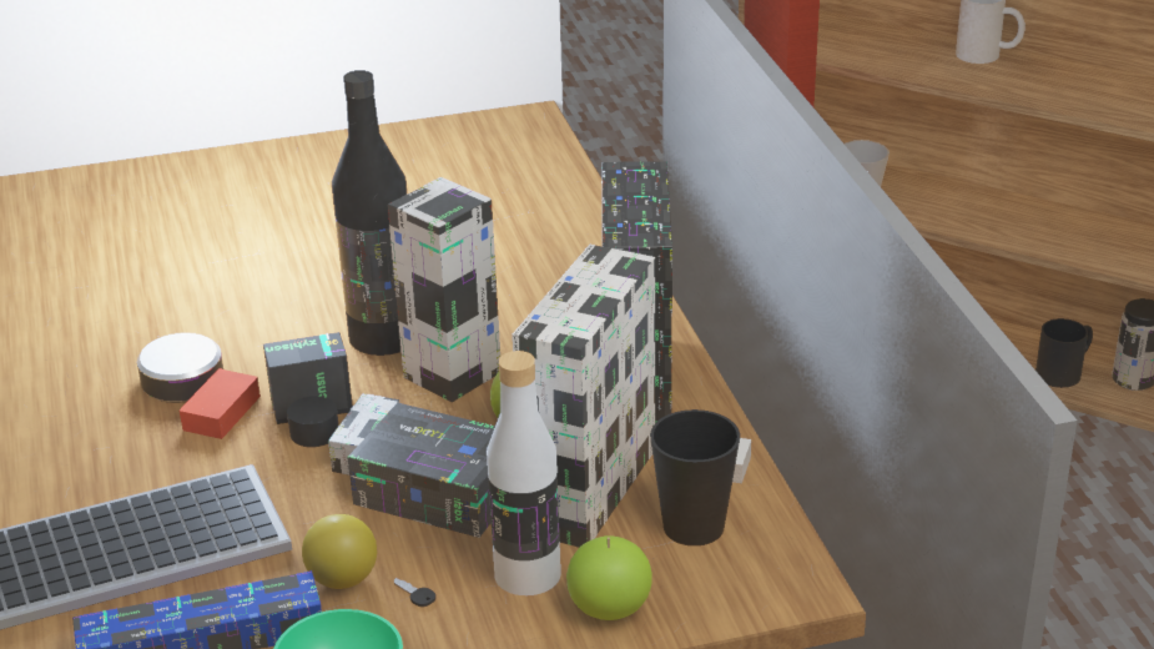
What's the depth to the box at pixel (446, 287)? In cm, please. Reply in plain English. The depth is 189 centimetres.
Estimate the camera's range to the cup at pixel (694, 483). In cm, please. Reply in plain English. The cup at pixel (694, 483) sits about 172 centimetres away.
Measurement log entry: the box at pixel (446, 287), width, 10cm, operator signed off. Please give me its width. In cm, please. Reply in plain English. 10 centimetres wide.
